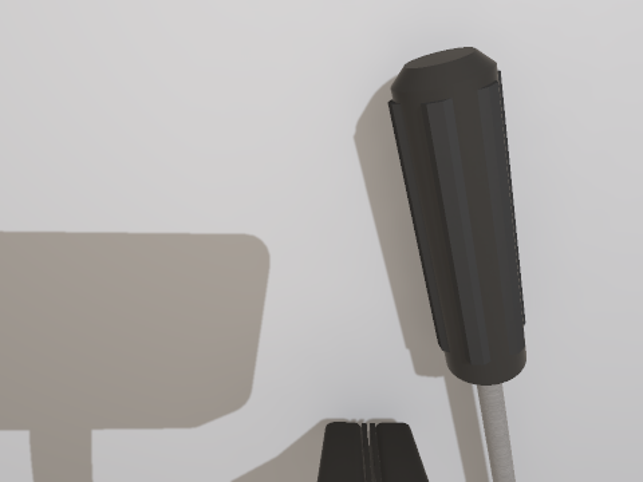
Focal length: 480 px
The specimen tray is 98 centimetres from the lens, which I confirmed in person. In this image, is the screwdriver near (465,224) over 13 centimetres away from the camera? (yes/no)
no
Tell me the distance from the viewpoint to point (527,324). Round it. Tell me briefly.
Estimated at 12 centimetres.
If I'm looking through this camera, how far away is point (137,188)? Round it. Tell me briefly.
10 centimetres from the camera.
